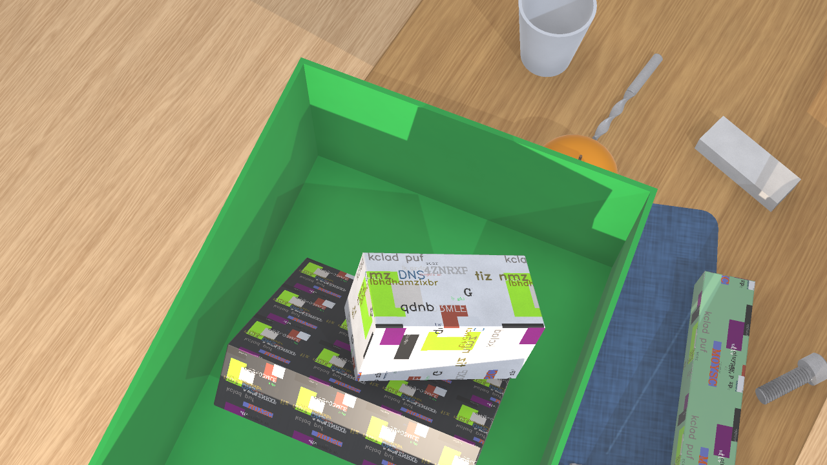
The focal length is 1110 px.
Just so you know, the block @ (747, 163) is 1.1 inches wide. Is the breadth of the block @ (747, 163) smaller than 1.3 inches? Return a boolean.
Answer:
True
